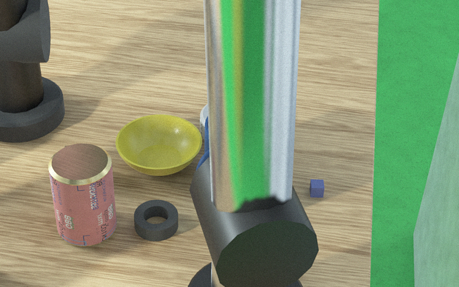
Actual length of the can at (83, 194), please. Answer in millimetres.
126
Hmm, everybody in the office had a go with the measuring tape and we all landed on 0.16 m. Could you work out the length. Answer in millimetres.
160
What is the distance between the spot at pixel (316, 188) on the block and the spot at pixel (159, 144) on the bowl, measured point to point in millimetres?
300
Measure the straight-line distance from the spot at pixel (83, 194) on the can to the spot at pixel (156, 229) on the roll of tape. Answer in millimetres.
139
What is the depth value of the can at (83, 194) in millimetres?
1189
